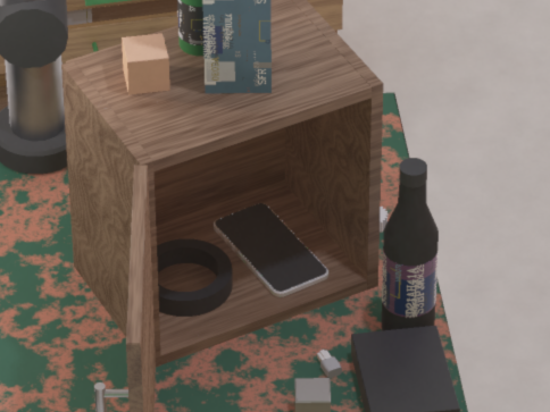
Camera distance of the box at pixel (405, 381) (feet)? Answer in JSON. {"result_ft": 10.5}
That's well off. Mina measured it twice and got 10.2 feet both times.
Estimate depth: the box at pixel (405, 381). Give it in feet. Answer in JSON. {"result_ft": 10.2}
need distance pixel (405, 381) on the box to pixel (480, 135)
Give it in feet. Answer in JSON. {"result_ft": 5.2}
